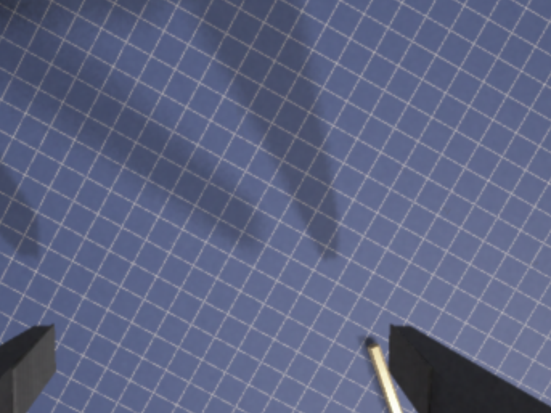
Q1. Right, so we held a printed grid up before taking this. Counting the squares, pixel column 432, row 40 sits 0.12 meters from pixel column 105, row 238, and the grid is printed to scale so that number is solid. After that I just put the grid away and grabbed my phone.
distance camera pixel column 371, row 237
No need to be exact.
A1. 0.19 meters

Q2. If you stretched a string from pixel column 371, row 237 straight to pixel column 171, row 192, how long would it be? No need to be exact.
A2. 0.07 meters

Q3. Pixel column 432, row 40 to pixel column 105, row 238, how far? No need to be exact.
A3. 0.12 meters

